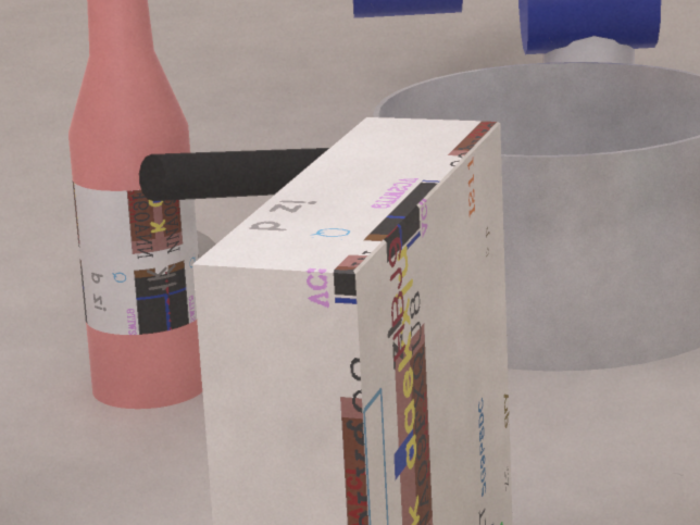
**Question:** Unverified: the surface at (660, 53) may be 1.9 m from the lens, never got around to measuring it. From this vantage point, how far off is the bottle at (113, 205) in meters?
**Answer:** approx. 1.055 m

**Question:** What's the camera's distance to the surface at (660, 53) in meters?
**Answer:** approx. 1.755 m

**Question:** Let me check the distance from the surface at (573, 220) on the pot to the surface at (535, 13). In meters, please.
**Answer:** approx. 0.243 m

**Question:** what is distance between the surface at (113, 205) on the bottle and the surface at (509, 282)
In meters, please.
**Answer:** approx. 0.205 m

